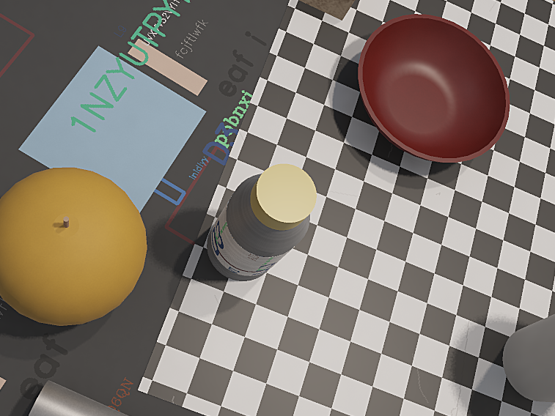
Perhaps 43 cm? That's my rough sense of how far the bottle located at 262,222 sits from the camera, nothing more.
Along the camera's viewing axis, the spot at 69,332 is 39 cm out.
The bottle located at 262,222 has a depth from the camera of 35 cm.
